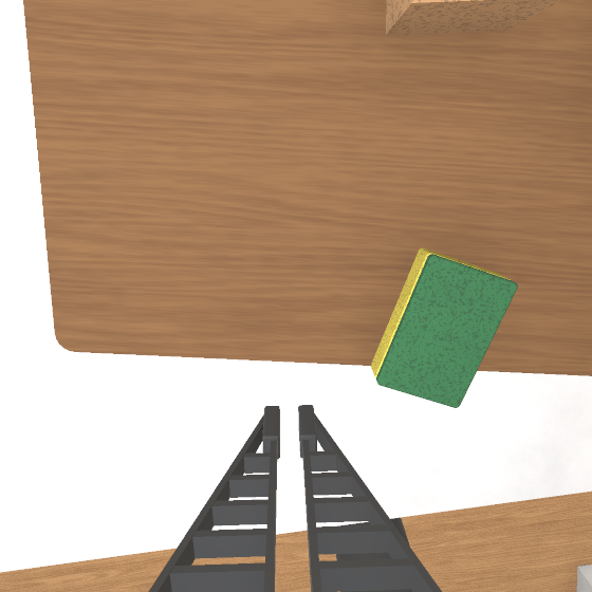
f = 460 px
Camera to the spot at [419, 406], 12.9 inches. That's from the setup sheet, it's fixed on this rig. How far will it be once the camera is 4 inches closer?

That would be 8.9 inches.

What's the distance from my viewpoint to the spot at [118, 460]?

That's 13.2 inches.

